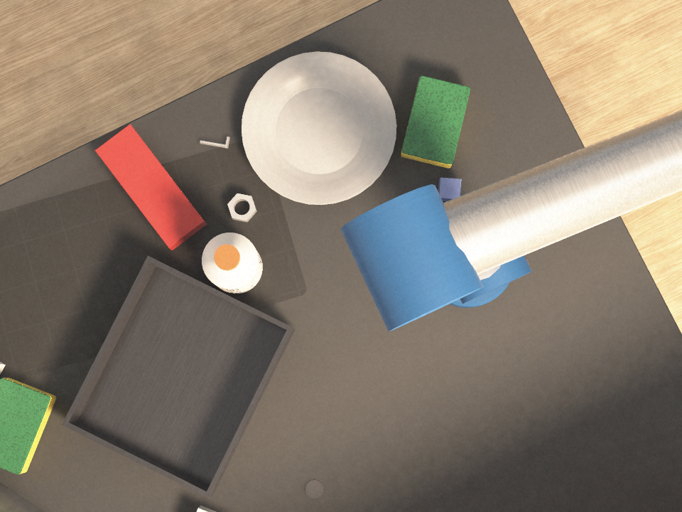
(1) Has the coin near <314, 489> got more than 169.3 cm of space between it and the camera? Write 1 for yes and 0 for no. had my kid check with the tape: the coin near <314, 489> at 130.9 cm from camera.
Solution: 0
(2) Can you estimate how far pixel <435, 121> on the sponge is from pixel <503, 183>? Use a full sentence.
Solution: The vector from pixel <435, 121> on the sponge to pixel <503, 183> has a length of 42.7 cm.
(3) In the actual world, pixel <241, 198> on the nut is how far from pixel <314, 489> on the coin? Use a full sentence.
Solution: Going straight from pixel <241, 198> on the nut to pixel <314, 489> on the coin covers 29.1 cm.
